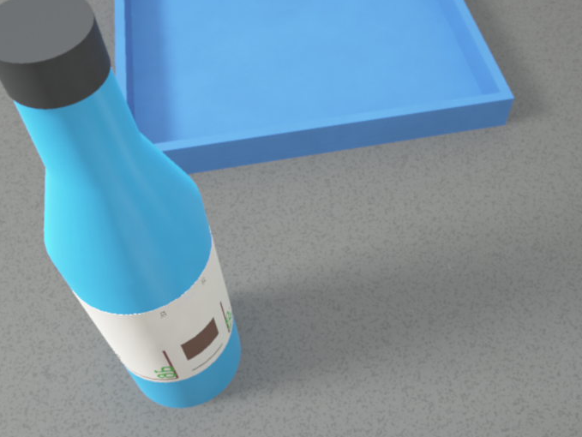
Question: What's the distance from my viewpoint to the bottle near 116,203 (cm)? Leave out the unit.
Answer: 21.4

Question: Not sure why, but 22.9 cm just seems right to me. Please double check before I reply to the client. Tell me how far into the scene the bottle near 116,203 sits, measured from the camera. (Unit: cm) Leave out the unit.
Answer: 21.4

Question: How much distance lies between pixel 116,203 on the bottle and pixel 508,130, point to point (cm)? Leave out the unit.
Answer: 32

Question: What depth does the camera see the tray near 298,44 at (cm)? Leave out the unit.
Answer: 50.1

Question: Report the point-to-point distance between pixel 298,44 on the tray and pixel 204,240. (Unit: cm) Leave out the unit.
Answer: 28.9

